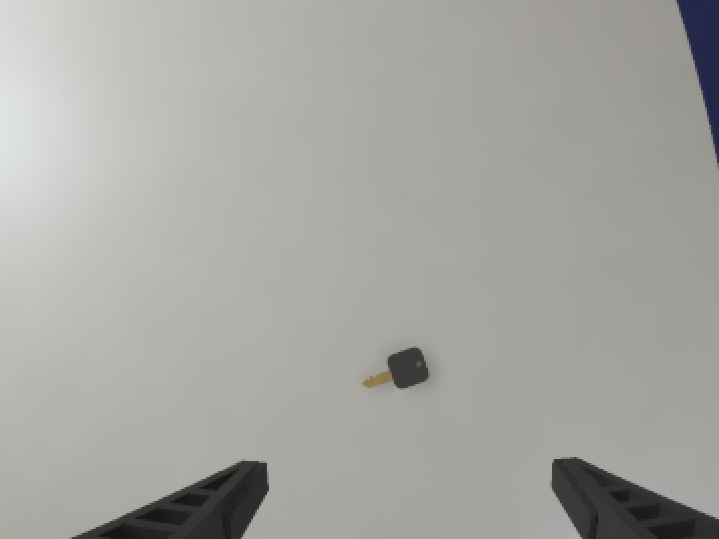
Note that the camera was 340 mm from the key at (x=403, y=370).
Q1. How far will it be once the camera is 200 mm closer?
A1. 140 mm

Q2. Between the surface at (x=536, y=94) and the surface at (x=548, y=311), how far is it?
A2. 148 mm

